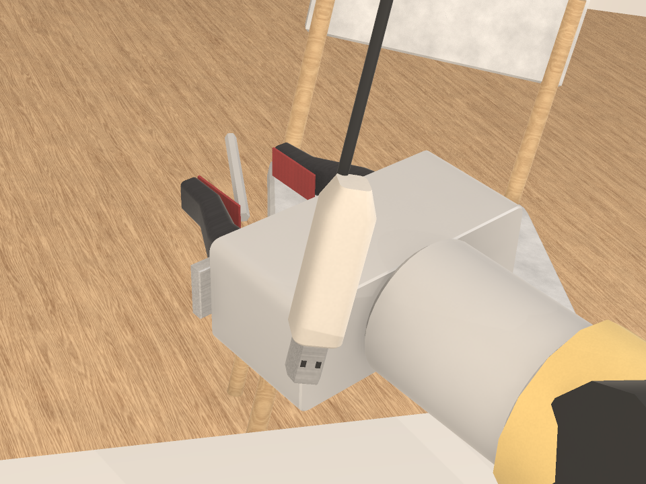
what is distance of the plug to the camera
24.4 cm
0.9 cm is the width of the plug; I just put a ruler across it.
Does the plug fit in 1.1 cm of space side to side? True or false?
true
